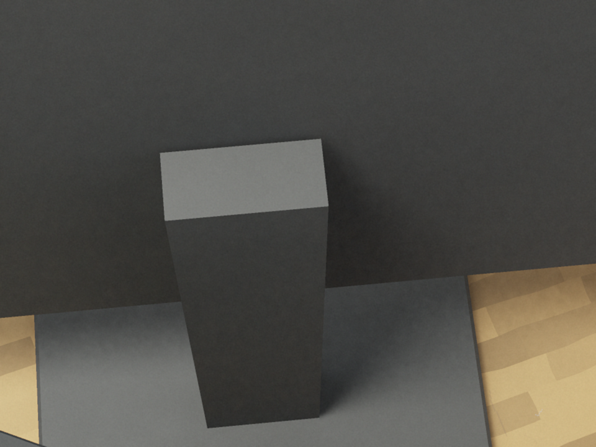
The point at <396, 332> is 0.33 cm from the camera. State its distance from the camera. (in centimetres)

It looks closer to 81 cm, so I'd double-check that 0.33 cm.

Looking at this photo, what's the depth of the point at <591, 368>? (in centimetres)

81.3 cm.

